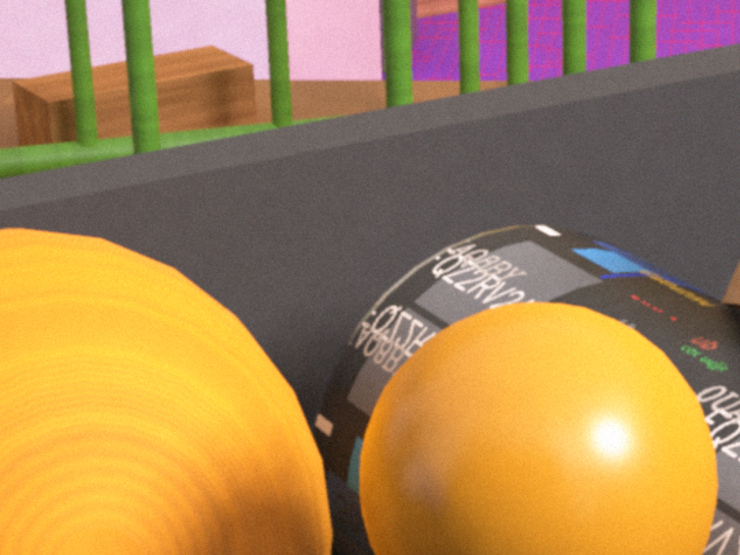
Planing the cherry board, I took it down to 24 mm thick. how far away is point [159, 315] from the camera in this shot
The scene depth at point [159, 315] is 293 mm.
